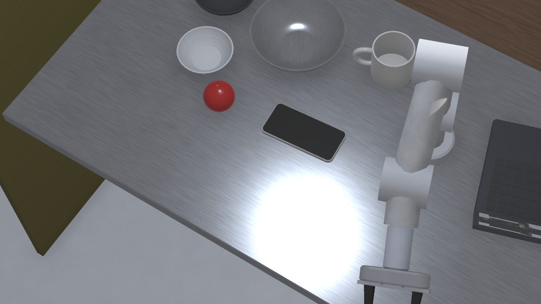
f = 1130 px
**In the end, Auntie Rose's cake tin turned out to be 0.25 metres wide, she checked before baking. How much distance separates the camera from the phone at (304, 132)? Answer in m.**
roughly 2.13 metres

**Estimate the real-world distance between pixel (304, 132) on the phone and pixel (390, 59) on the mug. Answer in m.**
roughly 0.24 metres

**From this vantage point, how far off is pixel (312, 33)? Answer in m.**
roughly 2.24 metres

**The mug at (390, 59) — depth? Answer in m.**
roughly 2.2 metres

